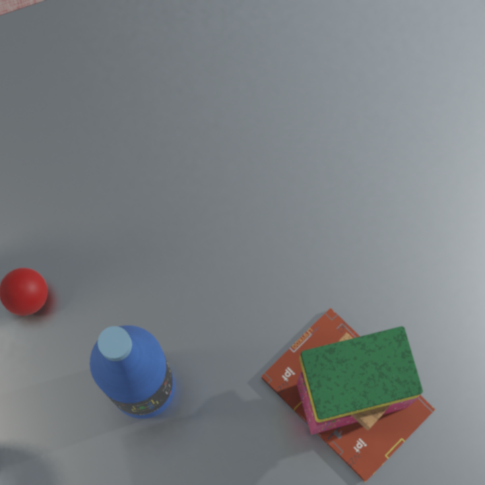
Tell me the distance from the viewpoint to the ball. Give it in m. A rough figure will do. 1.31 m.
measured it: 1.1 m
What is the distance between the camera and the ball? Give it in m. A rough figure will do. 1.1 m.
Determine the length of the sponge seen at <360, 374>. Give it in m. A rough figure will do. 0.1 m.
